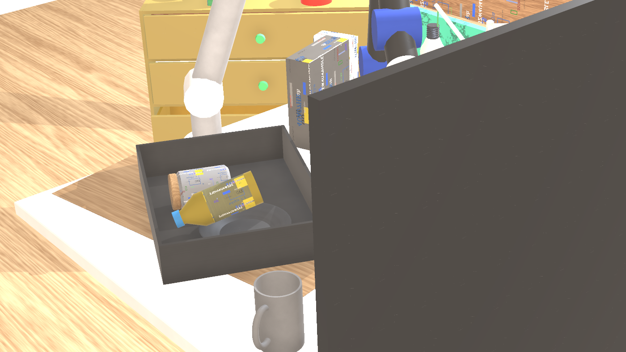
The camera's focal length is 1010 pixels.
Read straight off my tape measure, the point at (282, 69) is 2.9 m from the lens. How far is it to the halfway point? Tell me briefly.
That comes to 1.45 m.
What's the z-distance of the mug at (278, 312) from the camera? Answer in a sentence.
Measured from the camera, the mug at (278, 312) is 1.49 m away.
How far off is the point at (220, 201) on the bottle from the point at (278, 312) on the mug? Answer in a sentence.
The direct distance between the point at (278, 312) on the mug and the point at (220, 201) on the bottle works out to 0.37 m.
